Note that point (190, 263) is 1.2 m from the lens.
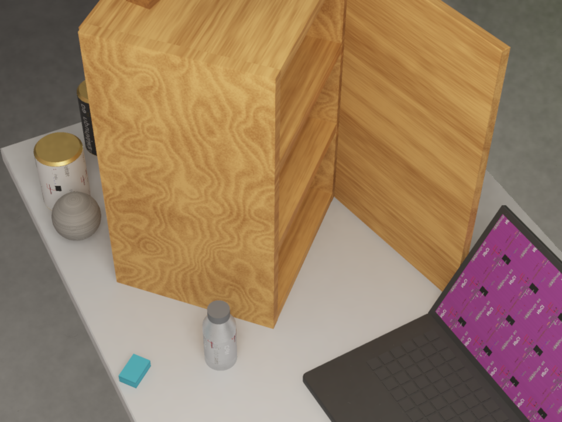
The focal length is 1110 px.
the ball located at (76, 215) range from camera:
1.28 m
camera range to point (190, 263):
1.2 m
